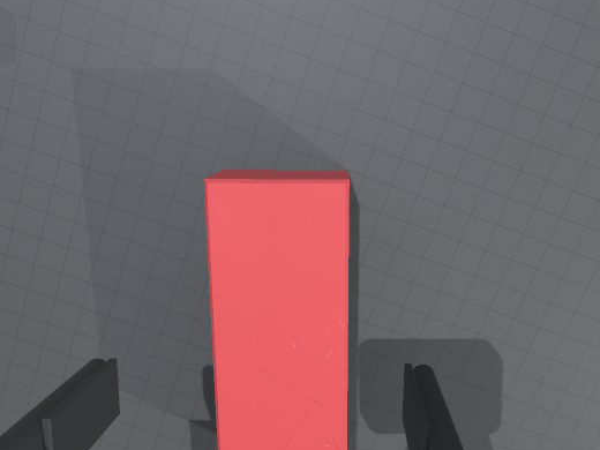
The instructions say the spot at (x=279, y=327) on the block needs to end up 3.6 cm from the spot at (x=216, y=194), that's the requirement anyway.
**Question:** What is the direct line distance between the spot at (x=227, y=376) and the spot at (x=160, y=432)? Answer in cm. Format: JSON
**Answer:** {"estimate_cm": 5.8}

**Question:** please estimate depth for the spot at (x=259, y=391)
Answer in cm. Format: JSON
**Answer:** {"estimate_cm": 18.6}

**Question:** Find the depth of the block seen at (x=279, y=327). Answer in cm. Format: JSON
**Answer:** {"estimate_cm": 18.2}

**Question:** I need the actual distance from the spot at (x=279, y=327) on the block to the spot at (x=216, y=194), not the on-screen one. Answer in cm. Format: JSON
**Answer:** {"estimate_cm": 4.5}

